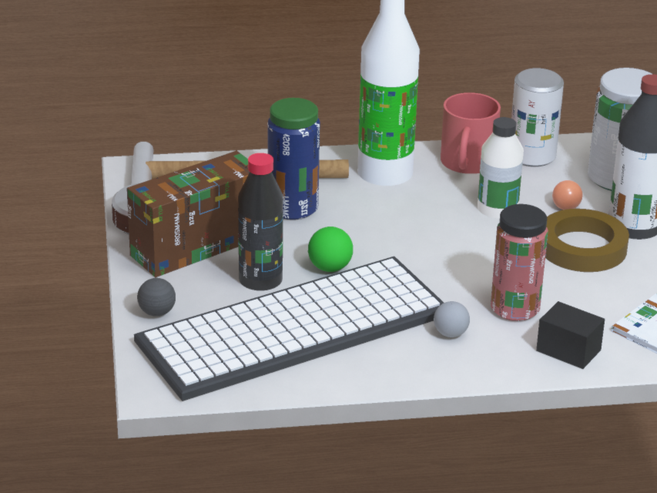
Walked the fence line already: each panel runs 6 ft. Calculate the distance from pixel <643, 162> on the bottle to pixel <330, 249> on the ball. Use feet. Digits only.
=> 1.4
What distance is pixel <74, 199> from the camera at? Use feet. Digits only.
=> 12.1
